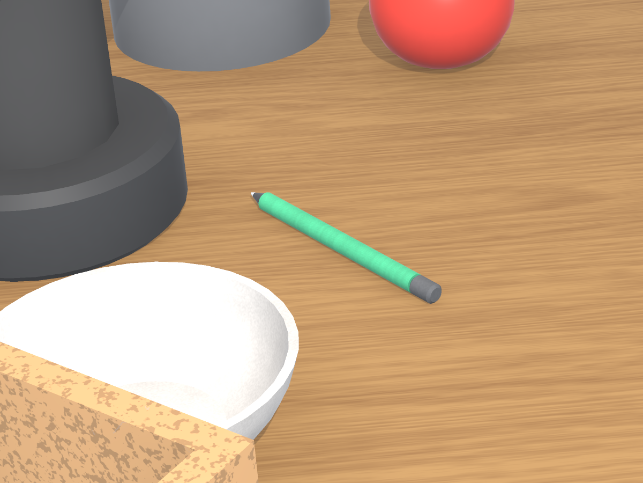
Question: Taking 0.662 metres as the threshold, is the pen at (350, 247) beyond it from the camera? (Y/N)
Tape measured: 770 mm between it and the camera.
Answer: Y

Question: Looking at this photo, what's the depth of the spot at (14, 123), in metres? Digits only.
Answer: 0.763

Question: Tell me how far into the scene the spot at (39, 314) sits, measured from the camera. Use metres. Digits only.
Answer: 0.682

